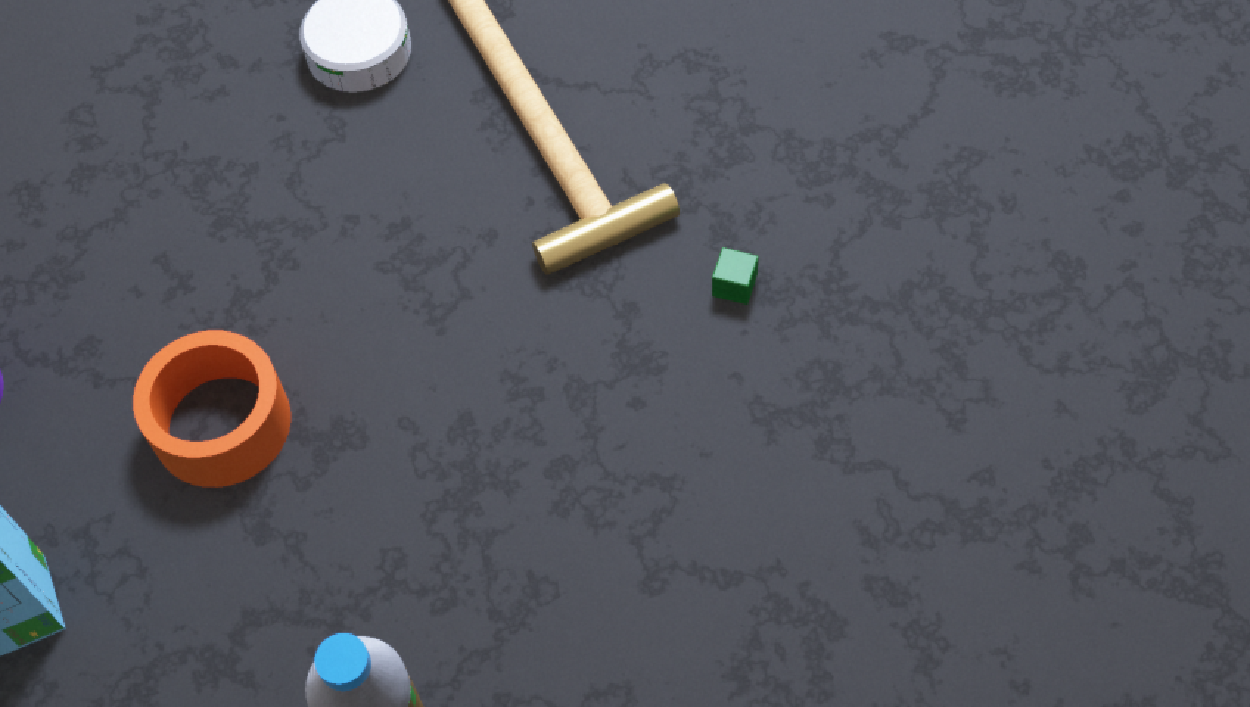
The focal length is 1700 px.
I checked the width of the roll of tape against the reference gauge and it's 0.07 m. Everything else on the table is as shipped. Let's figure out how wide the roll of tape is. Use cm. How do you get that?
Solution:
Real size ≈ 7.0 cm (your figure)
No estimate is needed, so the answer is 7.0 cm.
